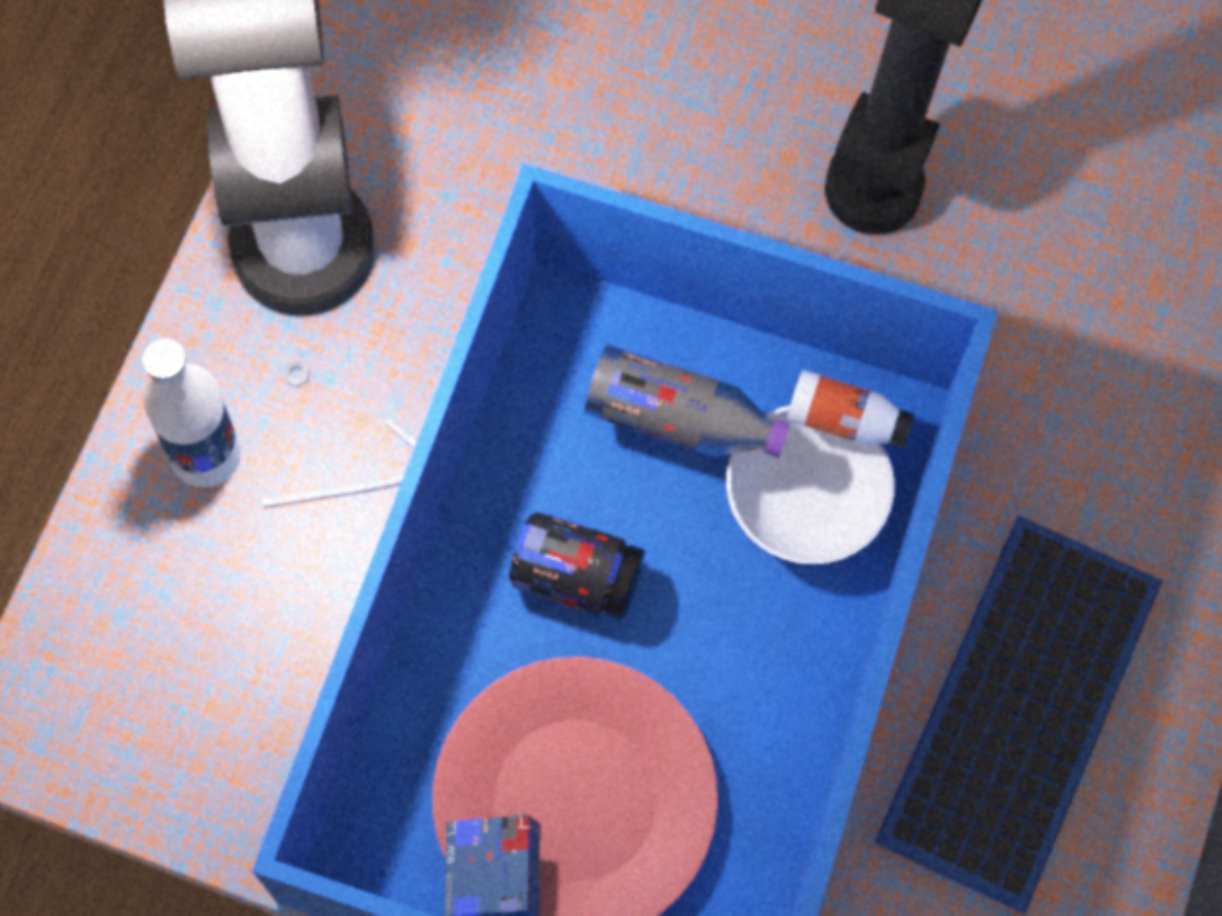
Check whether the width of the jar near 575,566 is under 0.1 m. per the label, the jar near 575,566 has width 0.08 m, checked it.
yes
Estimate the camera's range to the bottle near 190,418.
2.46 m
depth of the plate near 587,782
2.52 m
